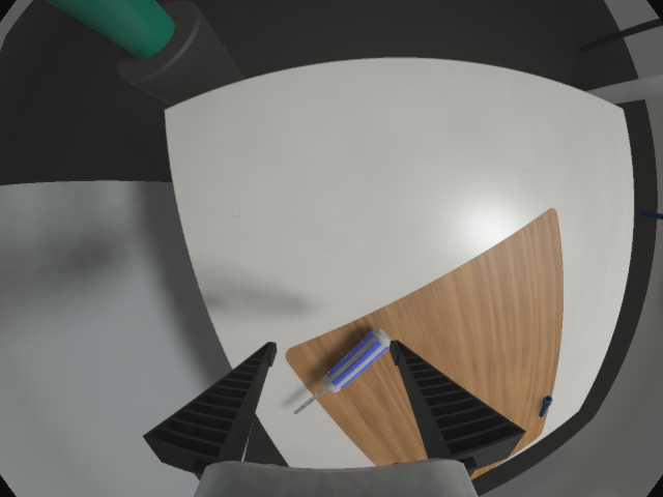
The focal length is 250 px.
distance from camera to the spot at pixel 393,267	7.5 in.
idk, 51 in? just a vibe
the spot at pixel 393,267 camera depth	7.5 in.
